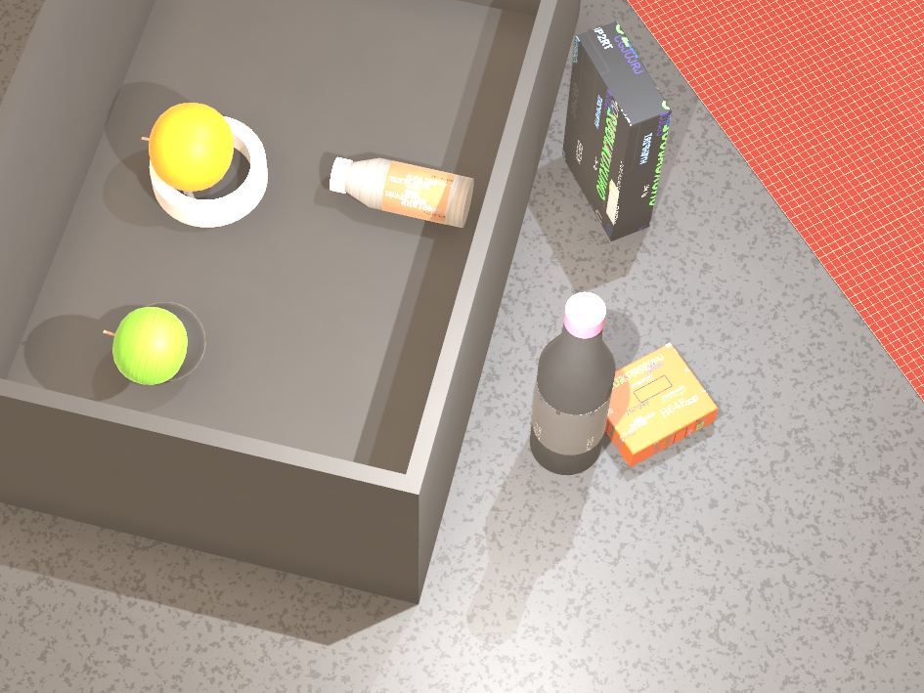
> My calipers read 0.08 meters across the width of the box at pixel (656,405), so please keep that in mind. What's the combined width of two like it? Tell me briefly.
It works out to 0.16 meters.
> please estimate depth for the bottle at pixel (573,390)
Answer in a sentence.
The bottle at pixel (573,390) is at a depth of 1.42 meters.
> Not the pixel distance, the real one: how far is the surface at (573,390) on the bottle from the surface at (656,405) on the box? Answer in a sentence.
Taking depth into account, the surface at (573,390) on the bottle and the surface at (656,405) on the box are 0.14 meters apart.
